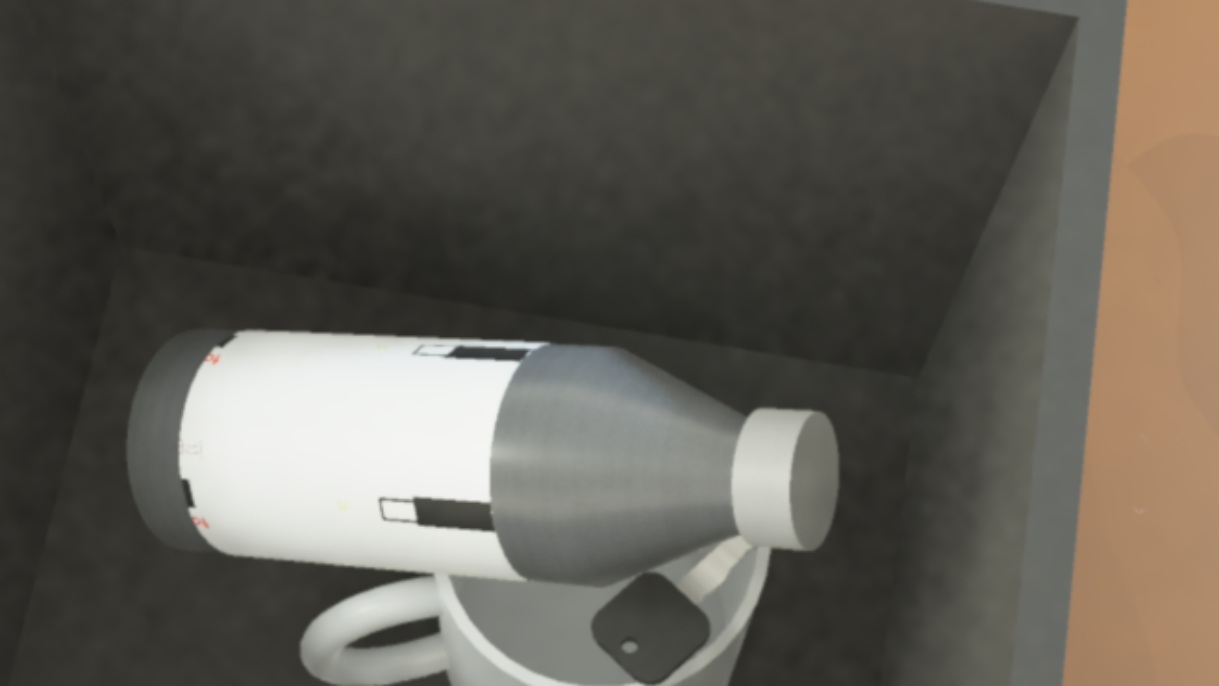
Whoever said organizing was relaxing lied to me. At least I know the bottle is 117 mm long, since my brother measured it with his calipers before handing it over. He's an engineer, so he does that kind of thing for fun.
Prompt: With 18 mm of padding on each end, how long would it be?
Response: 153 mm.

